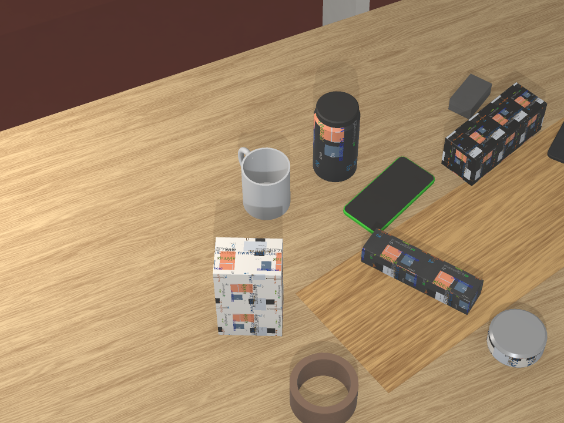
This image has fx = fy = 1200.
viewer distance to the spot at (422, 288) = 1.84 m.
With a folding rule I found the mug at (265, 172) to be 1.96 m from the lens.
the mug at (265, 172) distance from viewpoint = 1.96 m.
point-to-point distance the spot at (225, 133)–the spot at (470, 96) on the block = 0.42 m.
